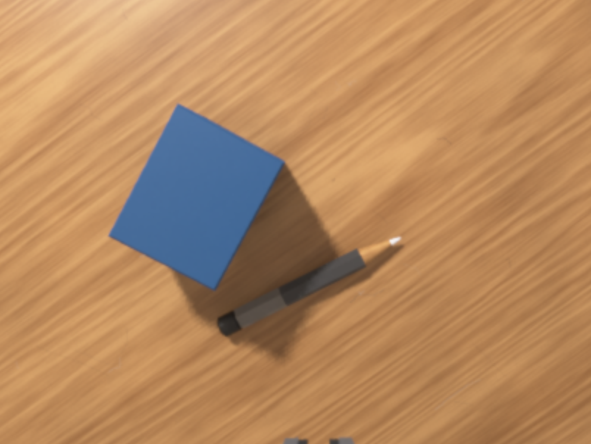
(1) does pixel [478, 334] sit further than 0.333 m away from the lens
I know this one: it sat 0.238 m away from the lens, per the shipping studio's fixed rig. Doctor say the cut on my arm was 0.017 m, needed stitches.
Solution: no
